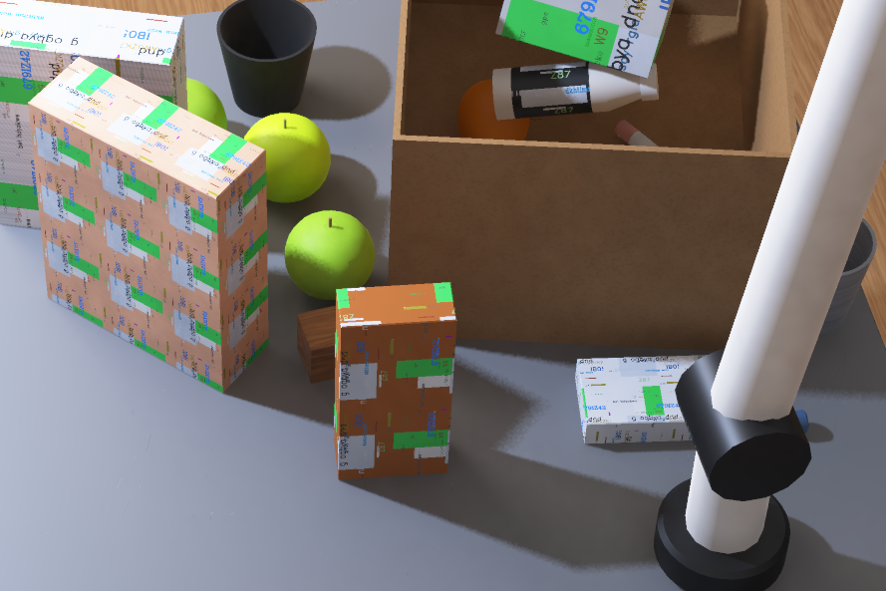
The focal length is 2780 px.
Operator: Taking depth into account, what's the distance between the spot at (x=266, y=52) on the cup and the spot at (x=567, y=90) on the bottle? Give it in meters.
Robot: 0.3 m
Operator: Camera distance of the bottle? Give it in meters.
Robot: 2.26 m
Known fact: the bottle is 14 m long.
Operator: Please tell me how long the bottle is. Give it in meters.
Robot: That 14 m doesn't fit this picture. I'd estimate 0.13 m.
